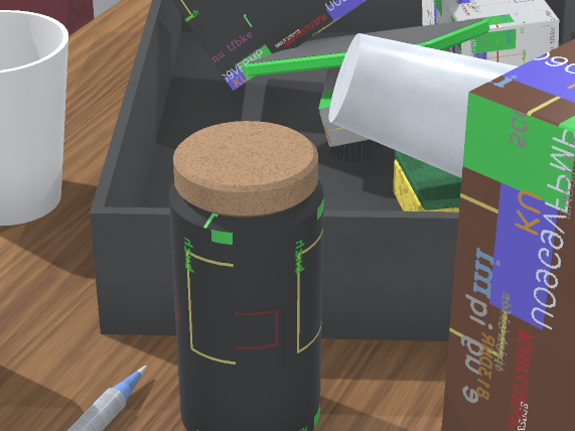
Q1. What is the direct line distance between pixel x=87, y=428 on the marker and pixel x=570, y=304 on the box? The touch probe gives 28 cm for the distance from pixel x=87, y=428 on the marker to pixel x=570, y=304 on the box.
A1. 28 cm.

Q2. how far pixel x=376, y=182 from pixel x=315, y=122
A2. 10.1 cm.

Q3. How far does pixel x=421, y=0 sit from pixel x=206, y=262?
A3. 57.7 cm.

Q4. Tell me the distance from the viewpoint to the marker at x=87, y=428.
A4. 71.7 cm.

